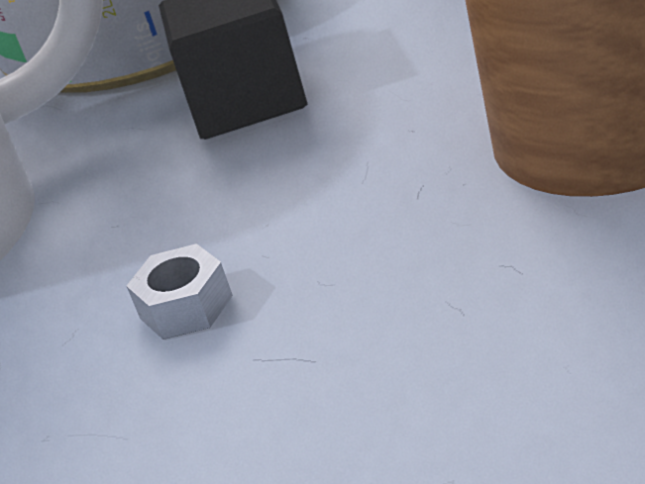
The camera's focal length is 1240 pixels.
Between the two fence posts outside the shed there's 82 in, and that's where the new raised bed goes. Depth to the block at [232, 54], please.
10.8 in.

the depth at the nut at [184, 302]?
8.8 in.

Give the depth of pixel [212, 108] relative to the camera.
11.1 in.

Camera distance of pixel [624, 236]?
8.8 in.

